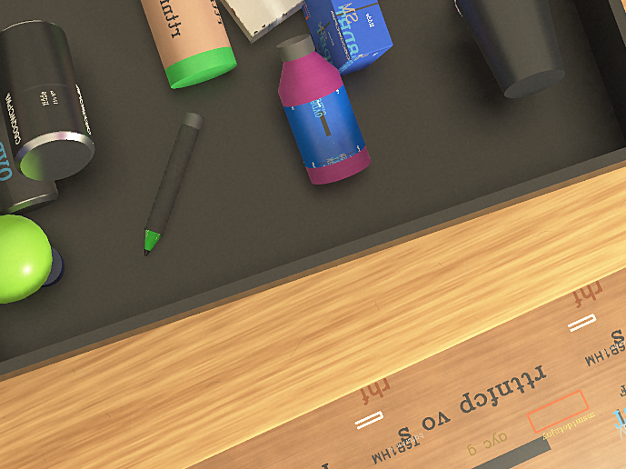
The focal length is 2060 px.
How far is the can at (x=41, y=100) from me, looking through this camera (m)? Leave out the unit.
1.65
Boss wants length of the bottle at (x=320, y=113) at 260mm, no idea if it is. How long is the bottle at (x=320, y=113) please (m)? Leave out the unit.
0.12
